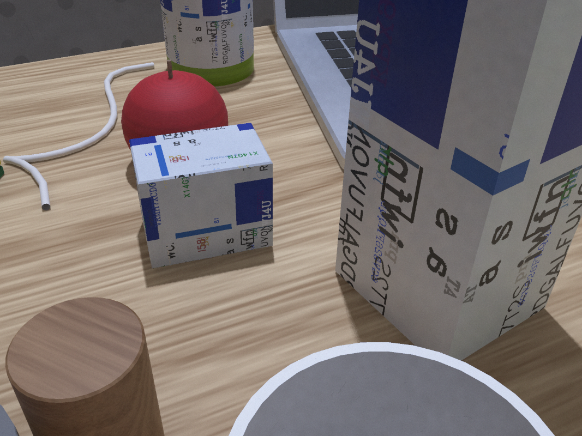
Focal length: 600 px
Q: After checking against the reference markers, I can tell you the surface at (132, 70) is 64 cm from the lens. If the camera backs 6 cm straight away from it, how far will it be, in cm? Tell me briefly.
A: It works out to 70 cm.
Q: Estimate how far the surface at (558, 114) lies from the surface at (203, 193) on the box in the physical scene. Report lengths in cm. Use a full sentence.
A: Going straight from the surface at (203, 193) on the box to the surface at (558, 114) covers 20.8 cm.
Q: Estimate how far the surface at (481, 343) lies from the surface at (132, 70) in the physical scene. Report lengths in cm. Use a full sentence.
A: The straight-line distance between the surface at (132, 70) and the surface at (481, 343) is 46.3 cm.
